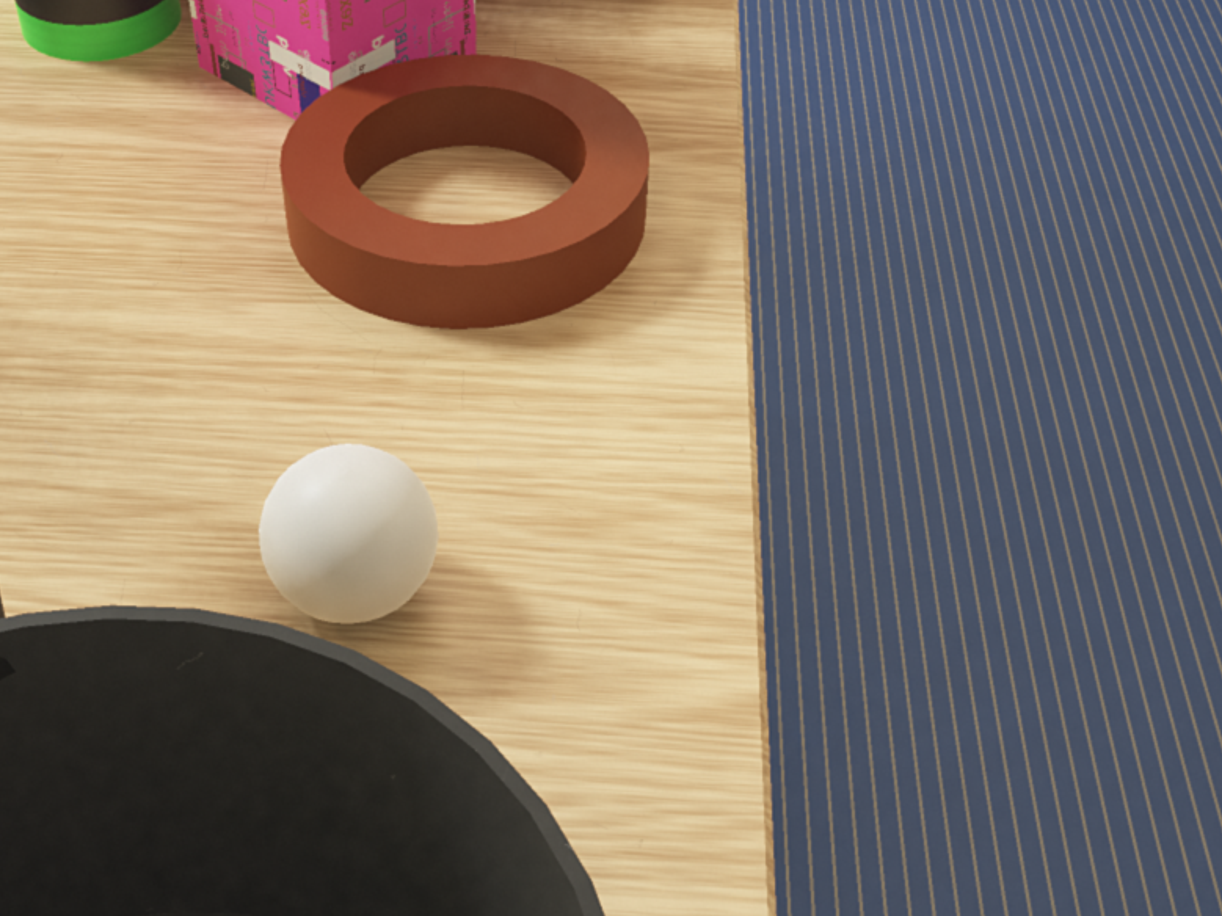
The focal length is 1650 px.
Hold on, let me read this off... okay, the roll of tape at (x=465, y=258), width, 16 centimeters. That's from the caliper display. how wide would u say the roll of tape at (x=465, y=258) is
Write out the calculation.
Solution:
Real size ≈ 16.0 cm (from the question)
There's nothing to calculate: the width is 16.0 cm.
